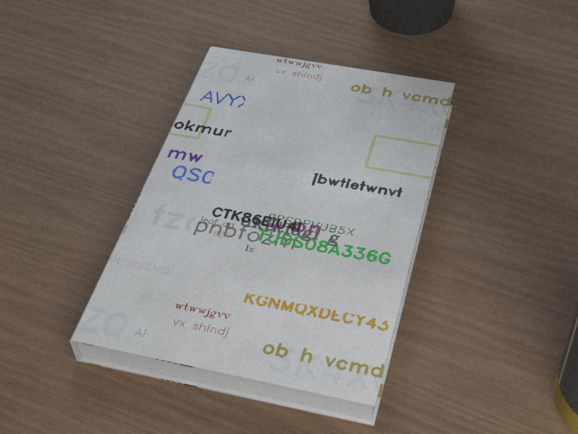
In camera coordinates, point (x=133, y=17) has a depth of 69.5 centimeters.
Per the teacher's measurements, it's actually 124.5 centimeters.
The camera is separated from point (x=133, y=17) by 124.5 centimeters.
